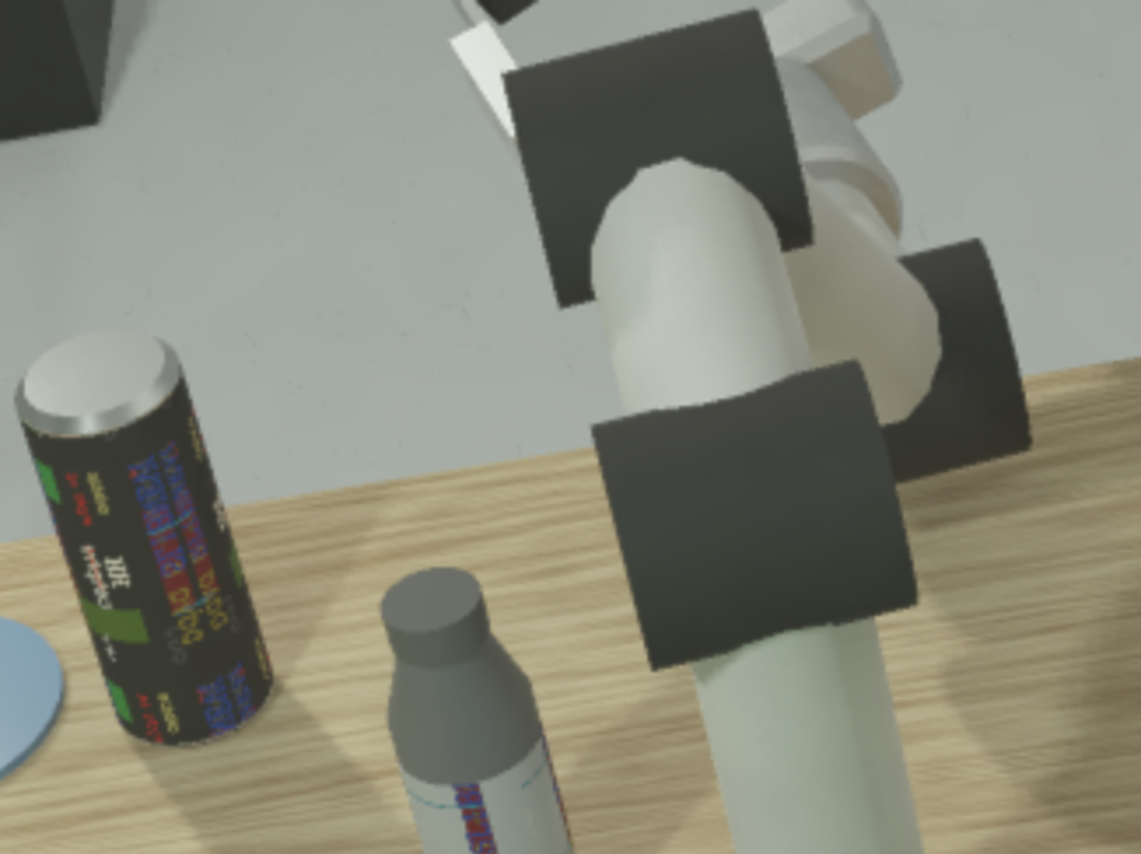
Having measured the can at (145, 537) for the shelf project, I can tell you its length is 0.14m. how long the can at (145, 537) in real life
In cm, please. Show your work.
Actual span ~ 14.0 cm (from the question)
So the length is 14.0 cm.
